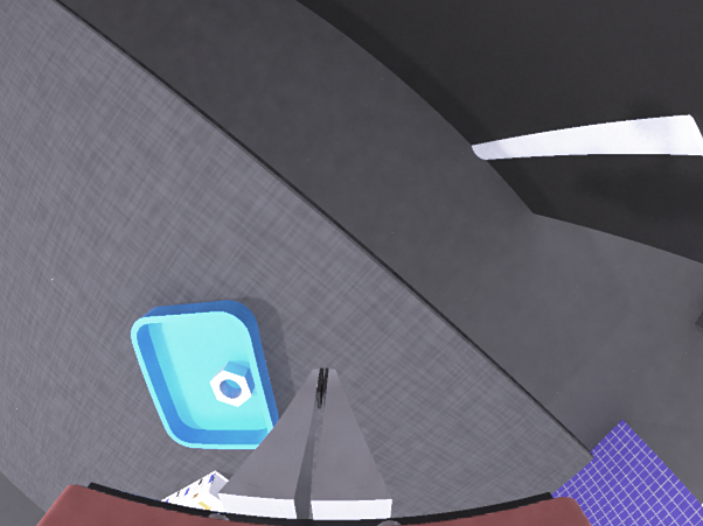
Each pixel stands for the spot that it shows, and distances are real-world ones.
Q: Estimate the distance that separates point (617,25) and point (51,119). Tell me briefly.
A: approx 54.6 cm
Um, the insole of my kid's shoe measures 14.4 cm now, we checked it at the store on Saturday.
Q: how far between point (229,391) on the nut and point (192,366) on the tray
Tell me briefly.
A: About 4.1 cm.
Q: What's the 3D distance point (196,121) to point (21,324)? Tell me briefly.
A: About 31.4 cm.
